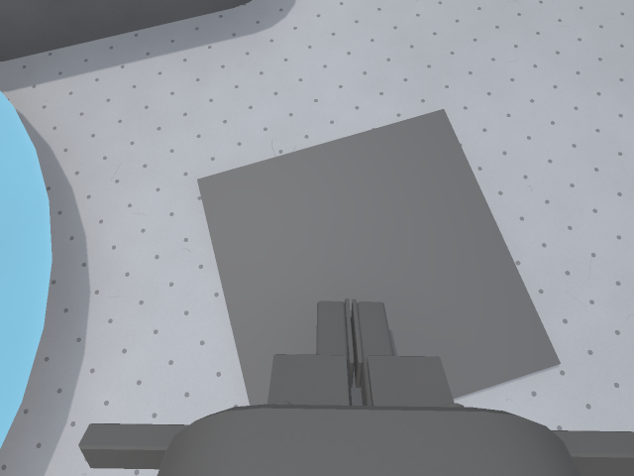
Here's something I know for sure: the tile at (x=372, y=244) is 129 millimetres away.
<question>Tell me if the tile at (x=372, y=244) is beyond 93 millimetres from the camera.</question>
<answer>Yes</answer>
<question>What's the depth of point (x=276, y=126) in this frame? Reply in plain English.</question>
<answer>145 millimetres from the camera.</answer>
